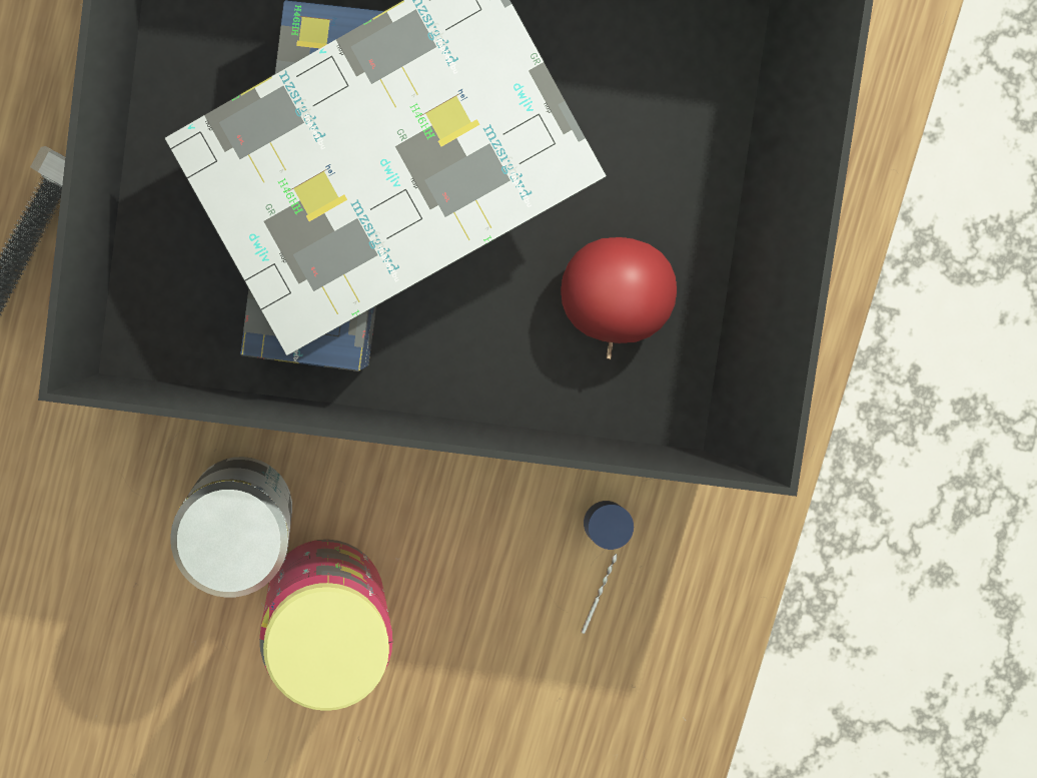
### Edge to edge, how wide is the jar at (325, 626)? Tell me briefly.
Edge to edge, the jar at (325, 626) spans 71 millimeters.

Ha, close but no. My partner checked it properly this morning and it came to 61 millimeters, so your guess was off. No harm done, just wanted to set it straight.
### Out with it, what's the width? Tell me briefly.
The width of the jar at (325, 626) is 61 millimeters.

